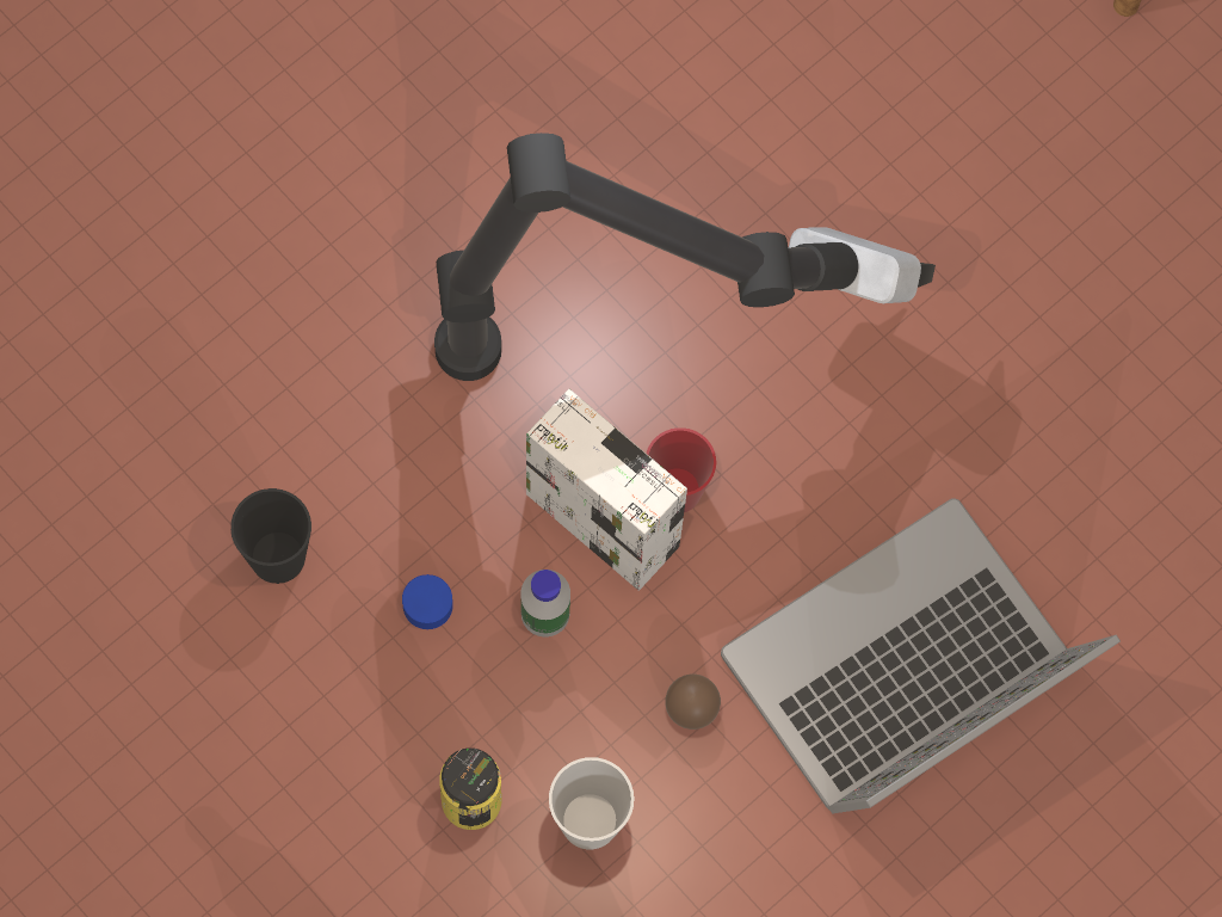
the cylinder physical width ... 0.05 m
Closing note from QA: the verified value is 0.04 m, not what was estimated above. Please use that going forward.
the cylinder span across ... 0.04 m
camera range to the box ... 2.96 m
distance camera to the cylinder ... 3.08 m
